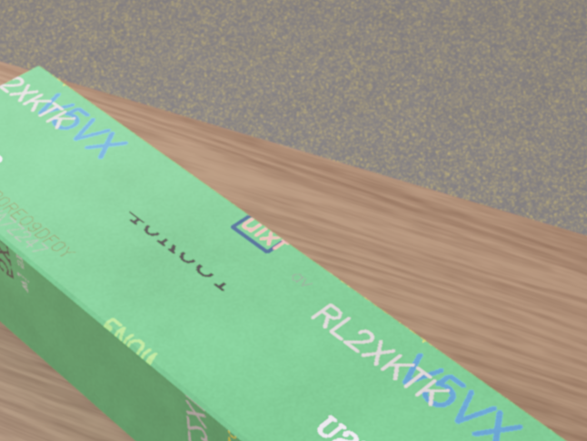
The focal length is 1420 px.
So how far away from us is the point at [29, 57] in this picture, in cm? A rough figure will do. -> 182
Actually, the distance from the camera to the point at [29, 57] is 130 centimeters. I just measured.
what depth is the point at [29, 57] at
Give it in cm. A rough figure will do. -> 130
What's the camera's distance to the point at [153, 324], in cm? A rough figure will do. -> 23
